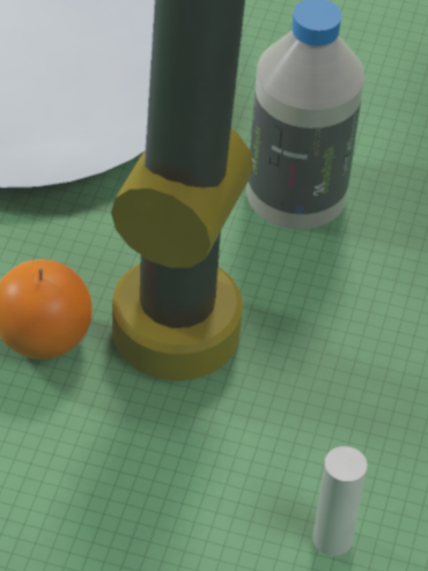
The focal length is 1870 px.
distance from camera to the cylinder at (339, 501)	106cm
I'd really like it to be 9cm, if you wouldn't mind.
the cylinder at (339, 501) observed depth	106cm
